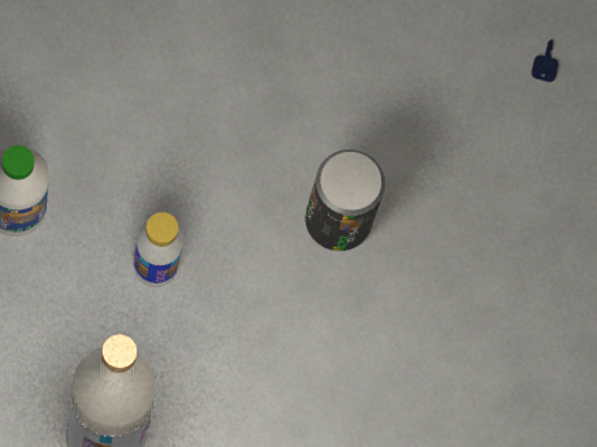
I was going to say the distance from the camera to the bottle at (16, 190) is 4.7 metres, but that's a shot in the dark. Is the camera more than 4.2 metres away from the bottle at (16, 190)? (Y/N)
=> N
